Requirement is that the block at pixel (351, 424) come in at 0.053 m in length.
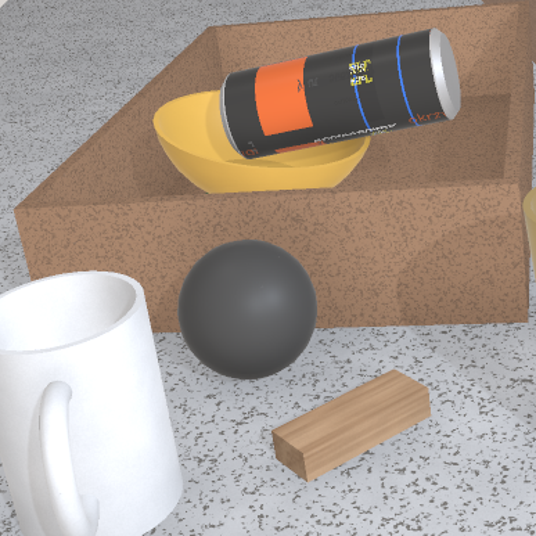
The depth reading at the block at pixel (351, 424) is 0.479 m.
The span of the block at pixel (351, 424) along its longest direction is 0.071 m.
